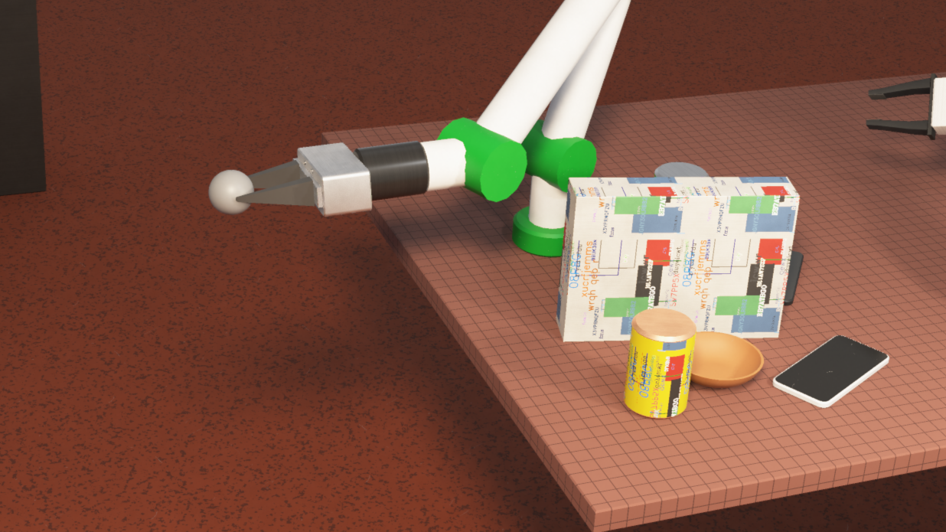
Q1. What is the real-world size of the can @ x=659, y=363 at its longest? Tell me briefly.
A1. It's about 0.13 metres long.

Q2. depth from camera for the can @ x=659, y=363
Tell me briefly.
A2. About 2.05 metres from the camera.

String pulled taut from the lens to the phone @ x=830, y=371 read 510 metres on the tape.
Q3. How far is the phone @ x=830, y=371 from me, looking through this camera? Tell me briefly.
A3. It looks closer to 2.19 metres, so I'd double-check that 510 metres.

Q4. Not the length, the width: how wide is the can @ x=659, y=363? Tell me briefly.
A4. Close to 0.07 metres.

